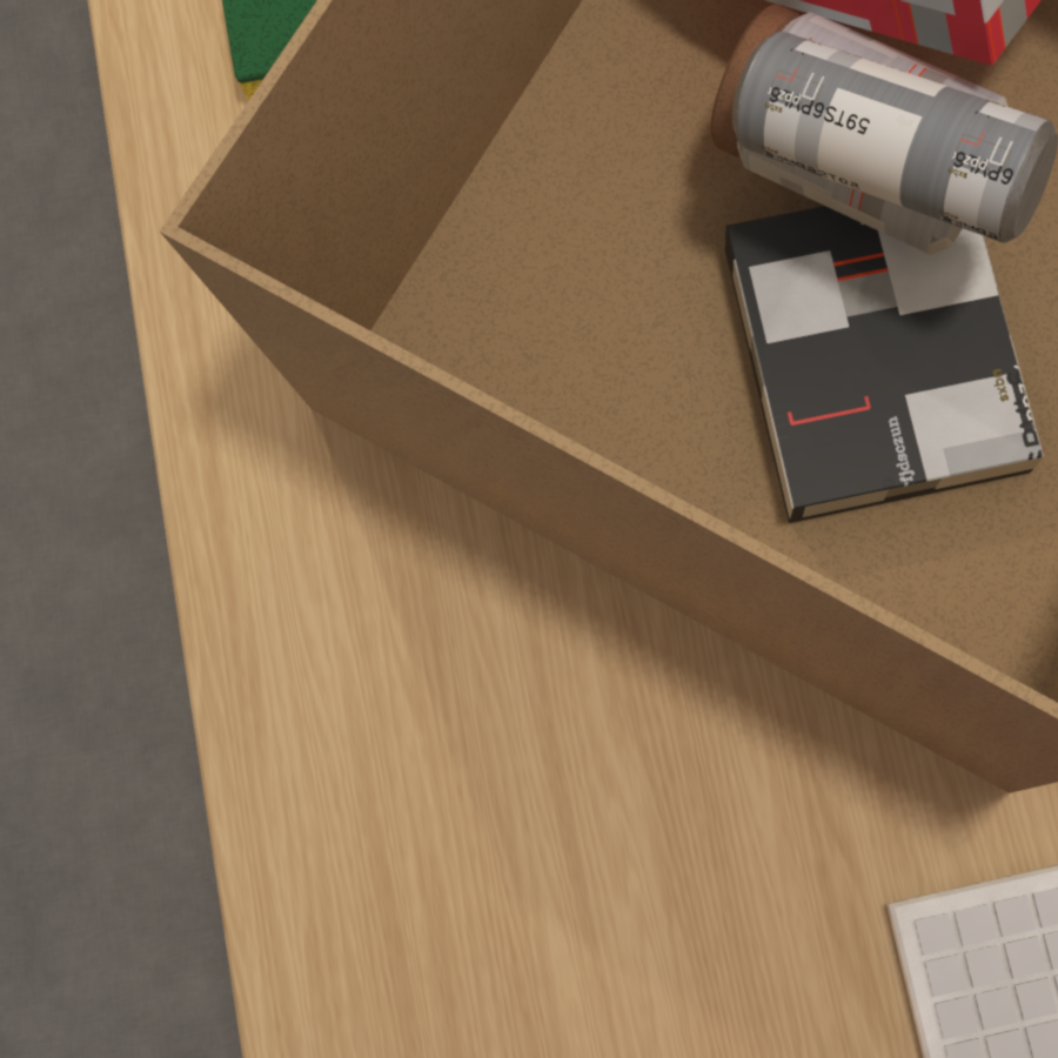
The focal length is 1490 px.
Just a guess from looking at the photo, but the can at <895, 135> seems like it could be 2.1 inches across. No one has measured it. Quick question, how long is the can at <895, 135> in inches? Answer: 5.4 inches
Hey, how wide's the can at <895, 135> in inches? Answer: 2 inches
